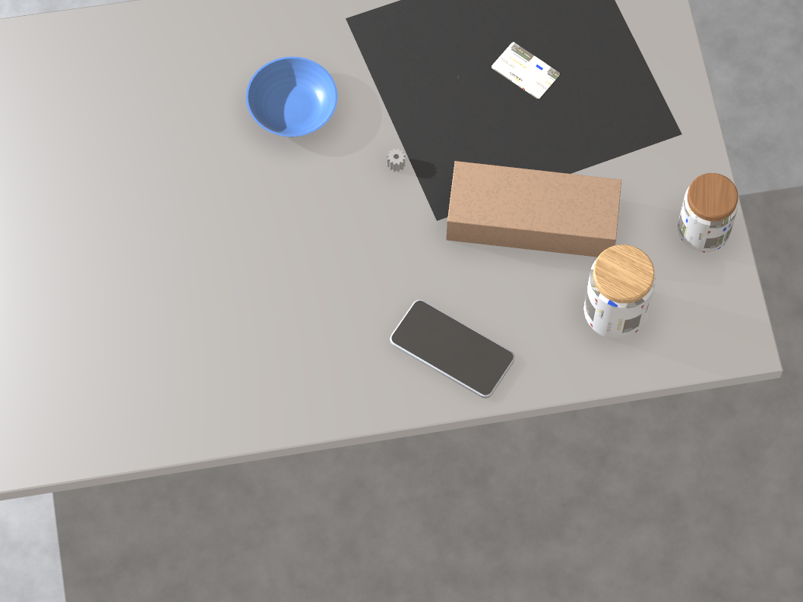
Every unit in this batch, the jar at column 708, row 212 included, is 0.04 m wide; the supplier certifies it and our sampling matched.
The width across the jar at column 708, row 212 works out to 0.04 m.
